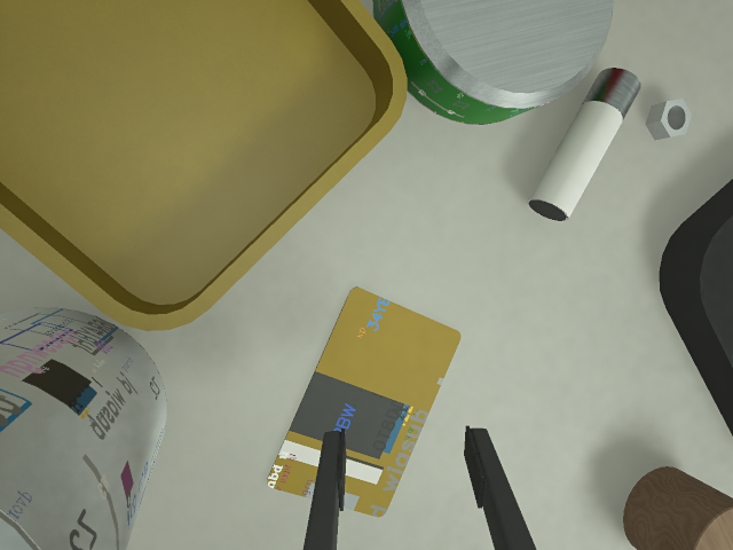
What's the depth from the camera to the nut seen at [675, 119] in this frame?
21.8 centimeters
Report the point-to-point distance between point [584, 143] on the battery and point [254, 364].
15.9 centimeters
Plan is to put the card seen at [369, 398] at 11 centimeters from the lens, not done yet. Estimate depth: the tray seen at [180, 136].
16 centimeters
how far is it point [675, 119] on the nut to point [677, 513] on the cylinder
18.3 centimeters
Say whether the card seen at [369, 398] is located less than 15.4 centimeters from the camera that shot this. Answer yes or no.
No
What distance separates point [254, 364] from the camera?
17.7 centimeters
